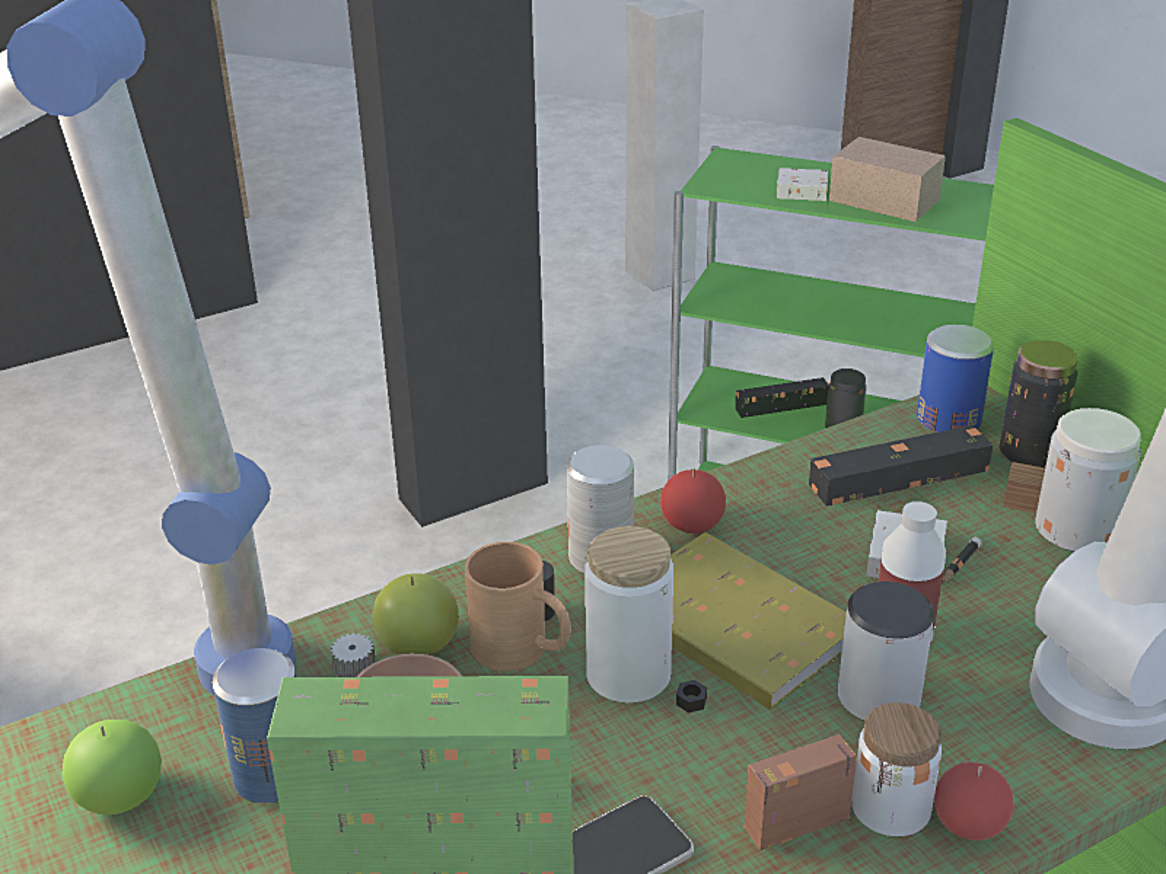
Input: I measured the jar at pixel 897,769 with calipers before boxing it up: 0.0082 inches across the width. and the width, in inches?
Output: It looks closer to 2.4 inches, so I'd double-check that 0.0082 inches.
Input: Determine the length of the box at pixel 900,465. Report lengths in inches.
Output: 8.2 inches
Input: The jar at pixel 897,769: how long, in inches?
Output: 4.2 inches
